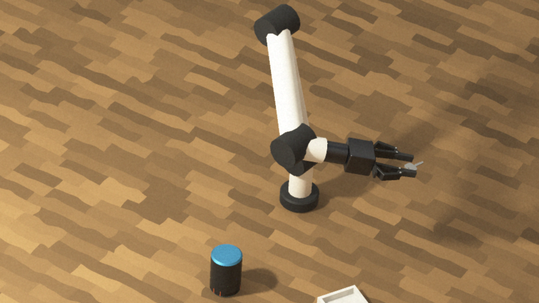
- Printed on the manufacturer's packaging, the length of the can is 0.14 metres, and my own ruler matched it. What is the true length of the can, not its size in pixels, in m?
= 0.14
